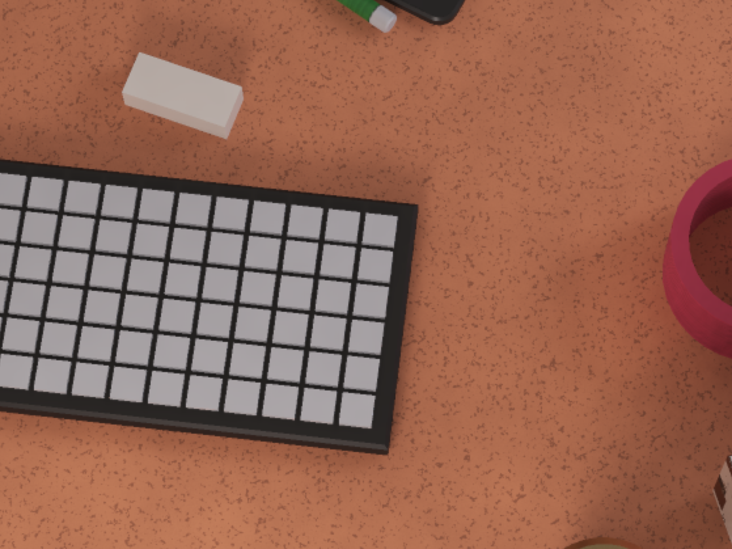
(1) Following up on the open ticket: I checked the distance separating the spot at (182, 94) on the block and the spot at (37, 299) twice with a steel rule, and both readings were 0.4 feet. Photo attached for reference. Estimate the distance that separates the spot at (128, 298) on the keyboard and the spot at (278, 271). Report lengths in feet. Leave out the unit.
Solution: 0.2
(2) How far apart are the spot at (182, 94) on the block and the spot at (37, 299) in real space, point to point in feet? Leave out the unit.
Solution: 0.4
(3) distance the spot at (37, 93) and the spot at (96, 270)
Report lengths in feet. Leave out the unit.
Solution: 0.3
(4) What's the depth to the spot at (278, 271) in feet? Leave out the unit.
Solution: 4.1
